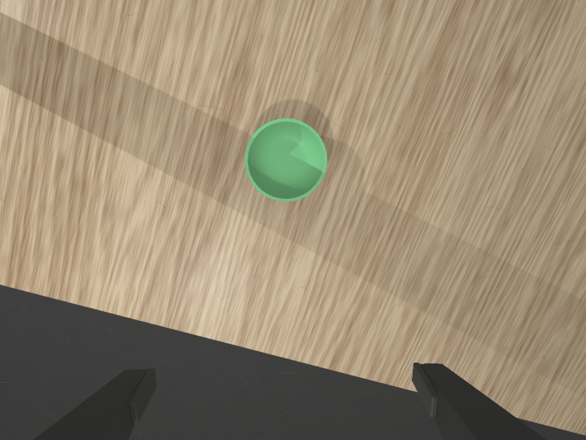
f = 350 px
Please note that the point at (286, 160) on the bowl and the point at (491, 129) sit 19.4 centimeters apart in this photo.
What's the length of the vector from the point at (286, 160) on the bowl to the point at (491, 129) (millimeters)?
194 mm
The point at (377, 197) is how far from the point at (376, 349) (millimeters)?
166 mm
